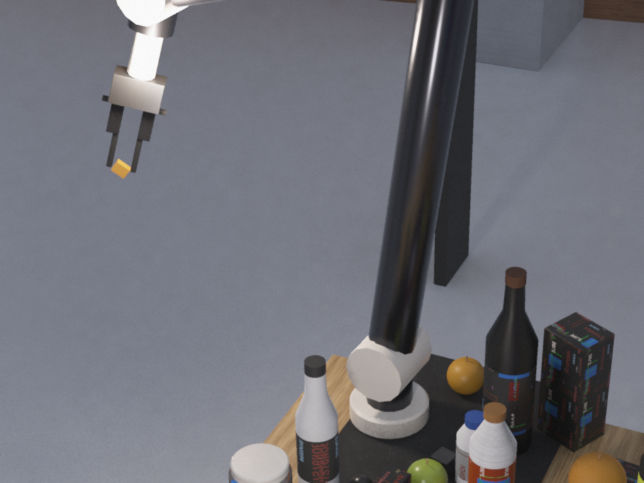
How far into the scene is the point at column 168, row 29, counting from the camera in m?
2.02m
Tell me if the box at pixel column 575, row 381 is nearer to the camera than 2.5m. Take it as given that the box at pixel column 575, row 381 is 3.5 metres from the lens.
no
